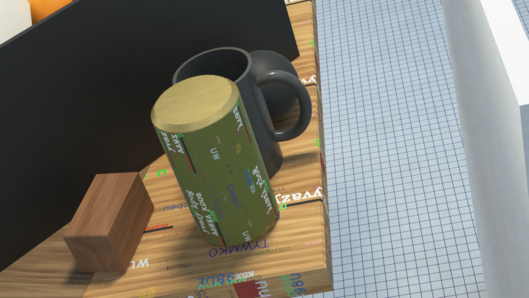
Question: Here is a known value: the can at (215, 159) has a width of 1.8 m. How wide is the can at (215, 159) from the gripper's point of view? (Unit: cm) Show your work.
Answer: 1.8 m can't be right, so I'll go by the picture.
Depth ≈ 63.0 cm
Endpoints: (176, 177), (257, 144)
Size in pixels = √((257 - 176)² + (177 - 144)²) = 87 px
Focal length ≈ 860 px
Actual size = depth · size in pixels / focal length = 63.0 · 87 / 860 = 6.4 cm
